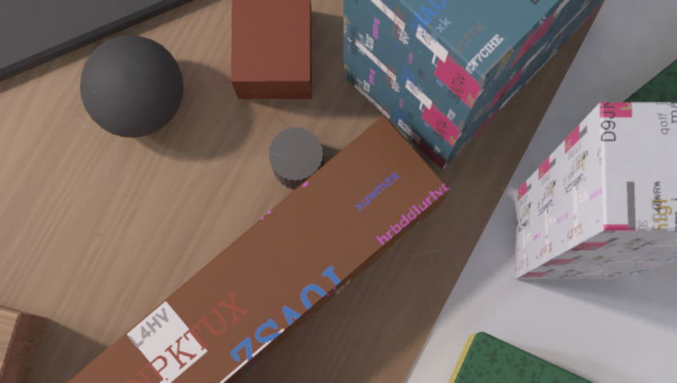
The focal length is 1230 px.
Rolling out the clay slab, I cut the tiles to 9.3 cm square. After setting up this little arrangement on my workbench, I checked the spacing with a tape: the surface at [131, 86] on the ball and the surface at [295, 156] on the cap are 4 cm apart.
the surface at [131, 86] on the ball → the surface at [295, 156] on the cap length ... 4 cm
